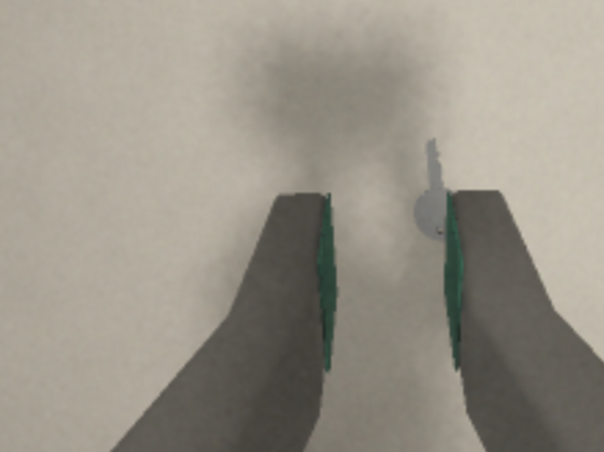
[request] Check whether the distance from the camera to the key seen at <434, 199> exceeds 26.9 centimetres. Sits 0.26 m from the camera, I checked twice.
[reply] No
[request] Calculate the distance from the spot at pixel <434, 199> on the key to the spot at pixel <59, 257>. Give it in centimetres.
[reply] 23.5 centimetres
